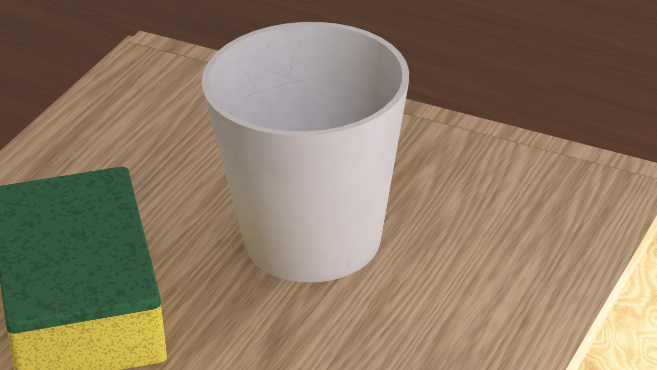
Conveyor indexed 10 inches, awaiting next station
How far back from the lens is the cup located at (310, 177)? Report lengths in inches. 29.7 inches
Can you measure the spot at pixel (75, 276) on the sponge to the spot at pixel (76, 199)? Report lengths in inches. 2.2 inches
